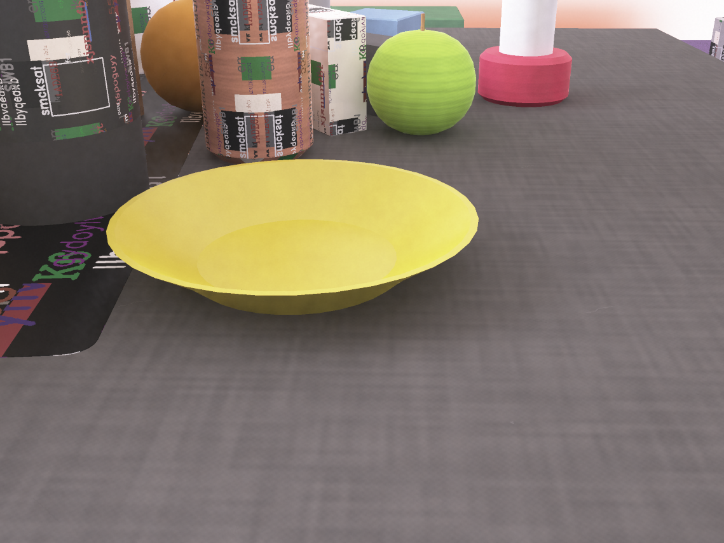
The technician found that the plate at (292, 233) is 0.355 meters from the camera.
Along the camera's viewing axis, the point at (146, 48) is 0.538 meters out.
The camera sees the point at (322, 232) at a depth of 0.355 meters.
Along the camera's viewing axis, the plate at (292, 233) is 0.355 meters out.
